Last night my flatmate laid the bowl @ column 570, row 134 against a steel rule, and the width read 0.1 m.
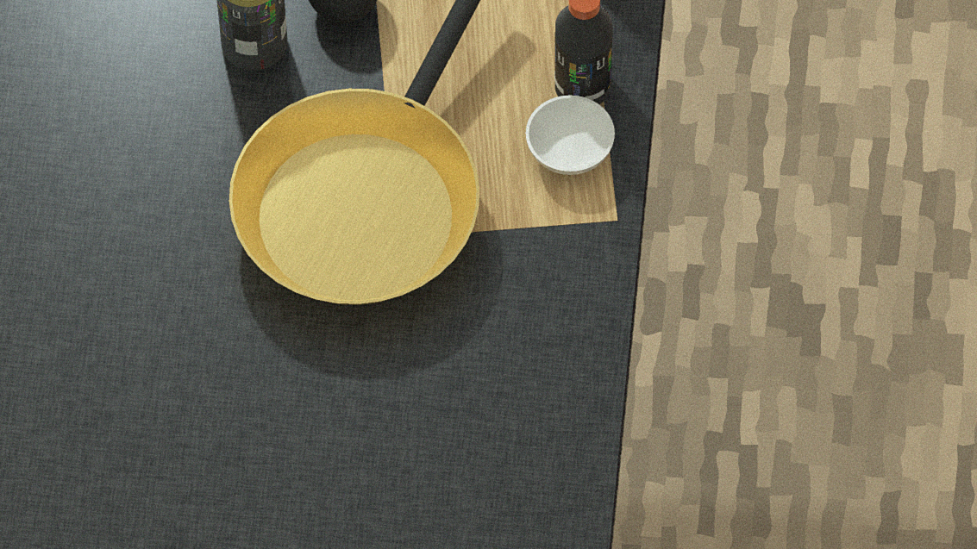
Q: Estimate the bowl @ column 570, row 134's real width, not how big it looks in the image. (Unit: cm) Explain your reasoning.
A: Real size = 10.0 cm, as given
Answer: 10.0 cm
